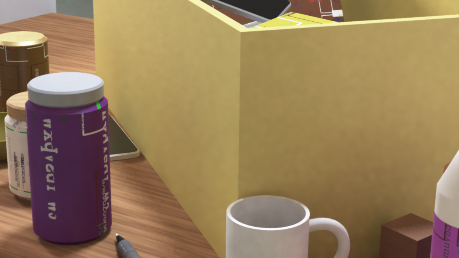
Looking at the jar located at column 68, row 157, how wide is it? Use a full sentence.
The true width of the jar located at column 68, row 157 is 73mm.
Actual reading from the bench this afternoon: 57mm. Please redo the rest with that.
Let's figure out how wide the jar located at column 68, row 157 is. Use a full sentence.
The jar located at column 68, row 157 has a width of 57mm.
